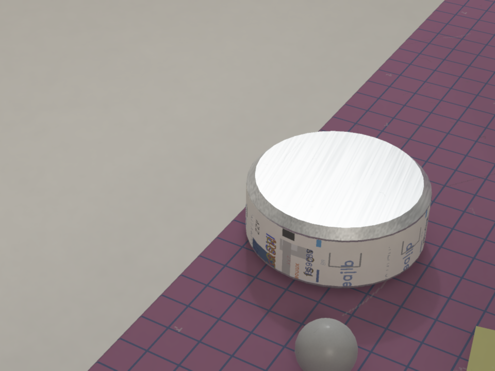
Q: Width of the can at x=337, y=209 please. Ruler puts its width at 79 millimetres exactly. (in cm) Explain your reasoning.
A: Real span ≈ 7.9 cm (from the question)
So the width is 7.9 cm.
